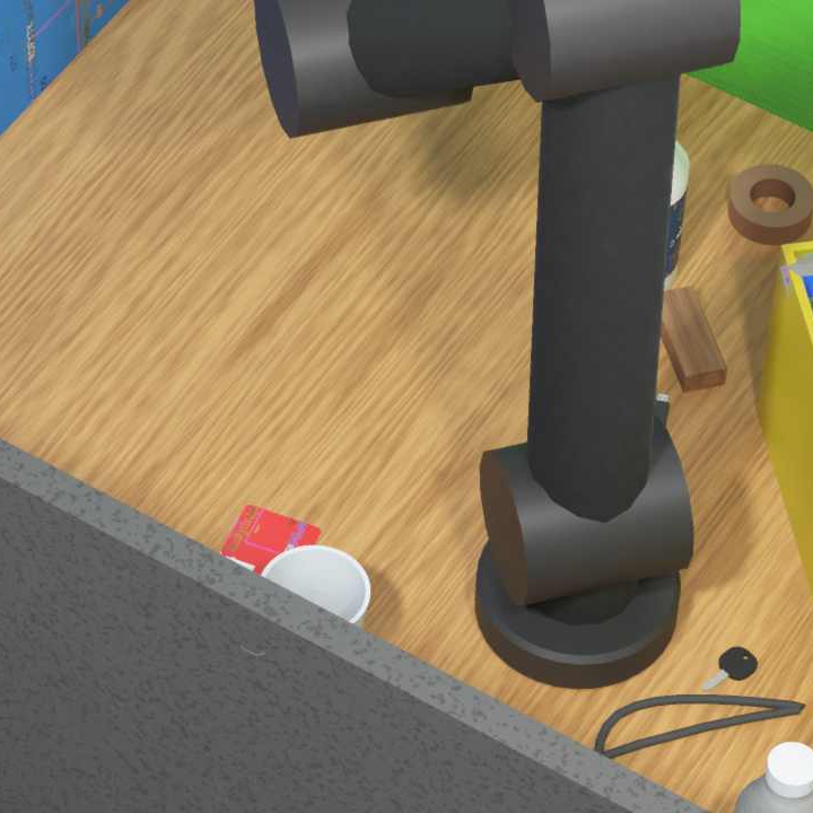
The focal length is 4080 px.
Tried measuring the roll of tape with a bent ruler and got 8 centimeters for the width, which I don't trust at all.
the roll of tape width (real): 6 centimeters.
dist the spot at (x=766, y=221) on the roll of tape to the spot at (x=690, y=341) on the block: 12 centimeters.
